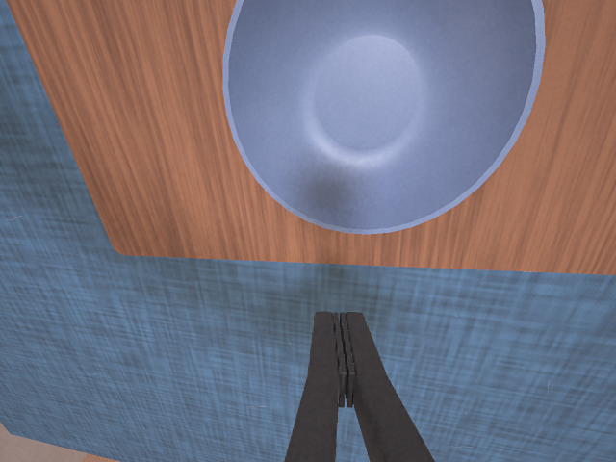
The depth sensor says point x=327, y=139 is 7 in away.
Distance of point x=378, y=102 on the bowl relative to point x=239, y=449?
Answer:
18 in
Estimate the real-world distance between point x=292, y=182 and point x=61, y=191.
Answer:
9 in
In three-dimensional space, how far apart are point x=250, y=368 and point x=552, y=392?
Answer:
Straight line: 11 in.
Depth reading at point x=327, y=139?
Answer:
No need to estimate: it's 7 in.
